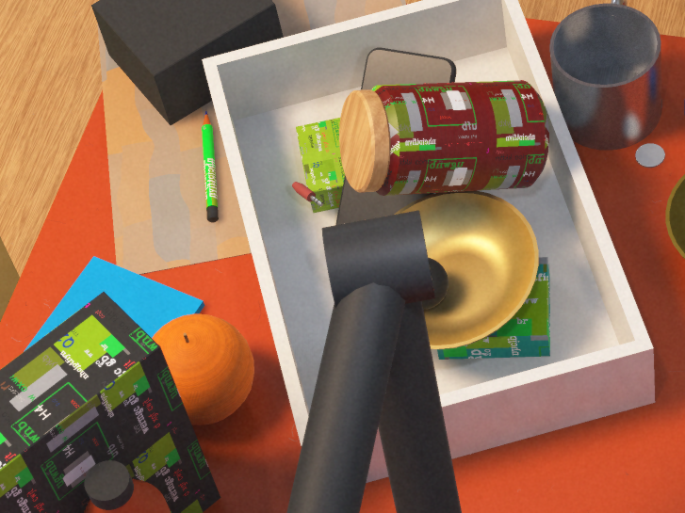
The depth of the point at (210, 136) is 1.7 metres.
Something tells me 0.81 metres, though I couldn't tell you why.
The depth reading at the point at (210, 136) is 1.7 metres.
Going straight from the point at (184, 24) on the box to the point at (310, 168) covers 0.17 metres.
